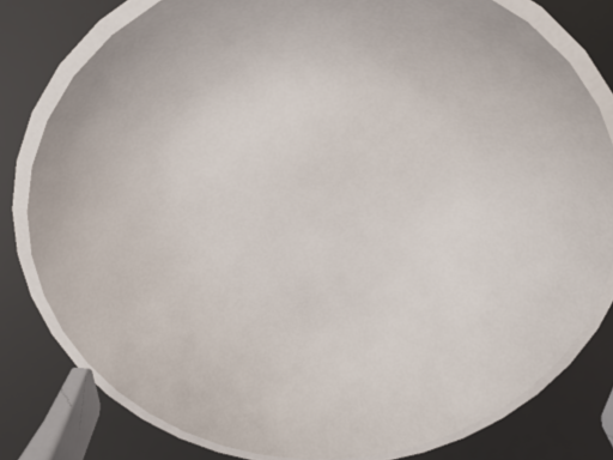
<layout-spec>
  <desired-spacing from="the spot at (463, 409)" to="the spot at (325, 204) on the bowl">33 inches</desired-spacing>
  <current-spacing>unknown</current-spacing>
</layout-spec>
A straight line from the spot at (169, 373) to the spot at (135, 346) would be 0.5 inches long.
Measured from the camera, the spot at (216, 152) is 5.9 inches away.
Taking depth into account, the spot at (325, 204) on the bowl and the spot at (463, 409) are 2.6 inches apart.
